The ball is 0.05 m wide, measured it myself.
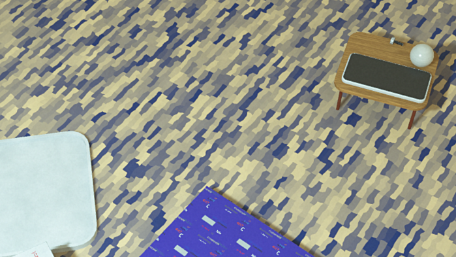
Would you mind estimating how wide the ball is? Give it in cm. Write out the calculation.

True size ~ 5.0 cm (given)
There's nothing to calculate: the width is 5.0 cm.
